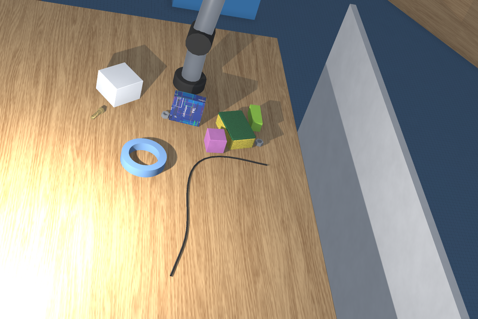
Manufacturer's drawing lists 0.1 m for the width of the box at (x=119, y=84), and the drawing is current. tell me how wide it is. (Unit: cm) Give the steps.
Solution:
True span = 10.0 cm (your figure)
No estimate is needed, so the answer is 10.0 cm.
